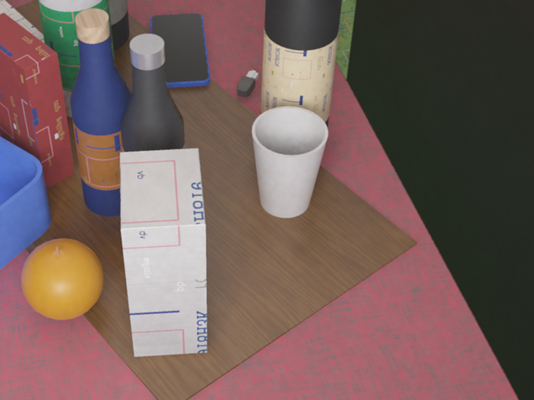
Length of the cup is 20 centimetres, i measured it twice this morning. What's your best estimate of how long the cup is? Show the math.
Real span ≈ 20.0 cm (from the question)
There's nothing to calculate: the length is 20.0 cm.
